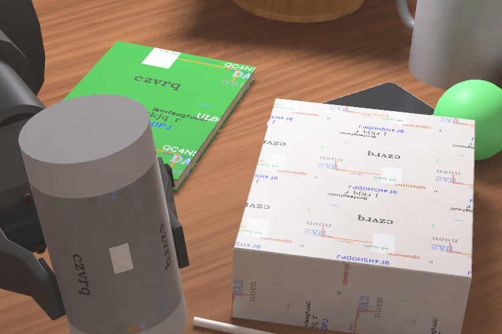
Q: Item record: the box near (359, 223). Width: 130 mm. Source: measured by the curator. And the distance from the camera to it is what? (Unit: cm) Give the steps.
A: Actual span = 13.0 cm (your figure)
Edge pixels: (246, 204), (472, 234)
Apparent span = √((472 - 246)² + (234 - 204)²) = 228 px
Focal length ≈ 1230 px
Depth = focal length · actual span / apparent span = 1230 · 13.0 / 228 = 70.1 cm
